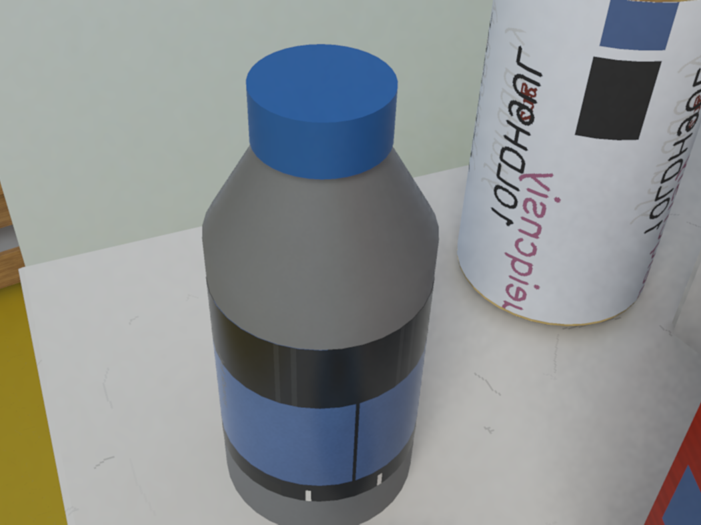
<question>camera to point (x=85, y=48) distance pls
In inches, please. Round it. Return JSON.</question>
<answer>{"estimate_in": 20}</answer>
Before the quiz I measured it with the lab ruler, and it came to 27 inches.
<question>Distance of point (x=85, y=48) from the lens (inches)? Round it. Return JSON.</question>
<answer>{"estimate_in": 27}</answer>
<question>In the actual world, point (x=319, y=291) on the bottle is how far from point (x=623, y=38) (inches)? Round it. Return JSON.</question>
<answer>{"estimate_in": 6}</answer>
